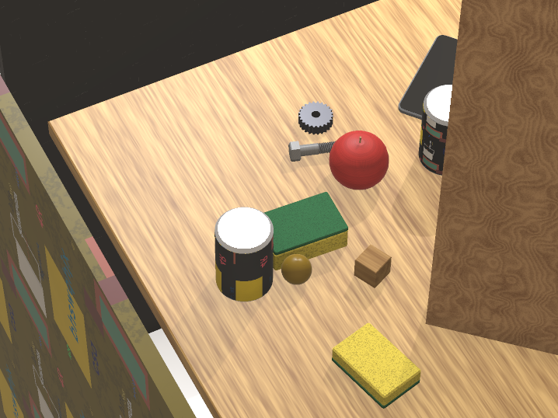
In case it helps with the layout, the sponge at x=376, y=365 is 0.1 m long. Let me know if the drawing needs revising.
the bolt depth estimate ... 2.68 m
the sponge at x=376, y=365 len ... 0.1 m
